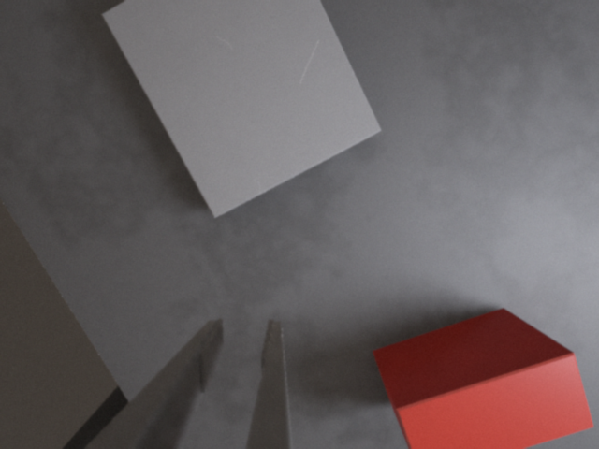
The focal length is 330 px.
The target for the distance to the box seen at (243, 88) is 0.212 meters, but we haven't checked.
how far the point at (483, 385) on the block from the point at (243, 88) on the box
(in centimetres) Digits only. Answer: 19.3
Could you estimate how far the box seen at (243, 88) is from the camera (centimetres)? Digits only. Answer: 17.7
